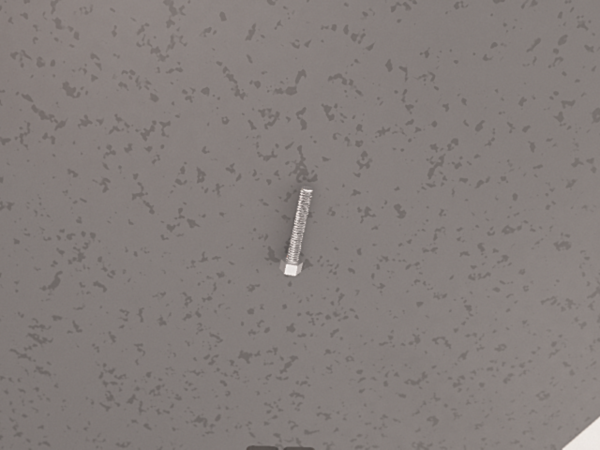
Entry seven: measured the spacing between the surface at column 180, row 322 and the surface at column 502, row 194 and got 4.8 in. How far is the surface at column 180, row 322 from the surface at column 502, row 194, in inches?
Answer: No need to estimate: it's 4.8 in.
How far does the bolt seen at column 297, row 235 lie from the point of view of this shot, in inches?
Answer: It's 7.1 in away.
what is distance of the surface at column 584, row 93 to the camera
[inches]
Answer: It's 6.6 in away.
